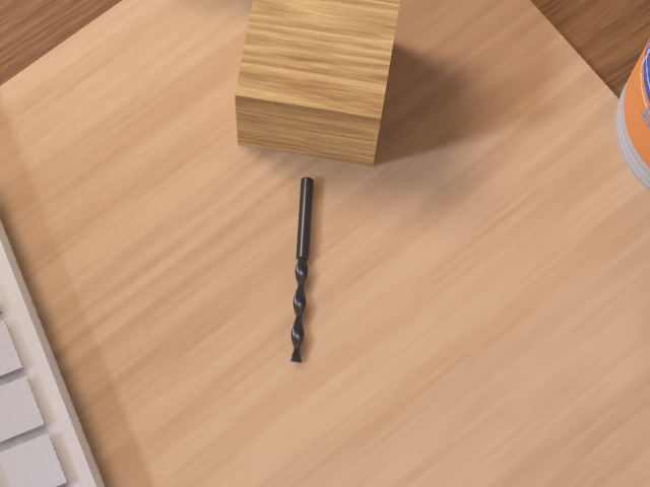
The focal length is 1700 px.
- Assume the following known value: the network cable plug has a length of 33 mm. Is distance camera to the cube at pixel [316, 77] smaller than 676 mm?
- yep
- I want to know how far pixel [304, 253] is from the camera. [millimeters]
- 543 mm
